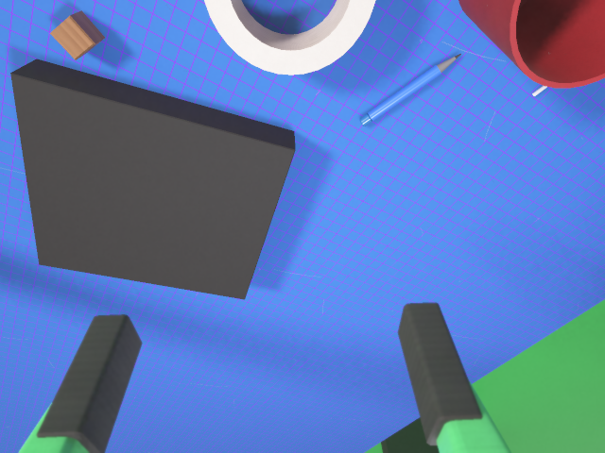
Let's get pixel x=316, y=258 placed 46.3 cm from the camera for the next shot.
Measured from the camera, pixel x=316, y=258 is 43.5 cm away.
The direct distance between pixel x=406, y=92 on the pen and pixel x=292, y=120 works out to 9.9 cm.
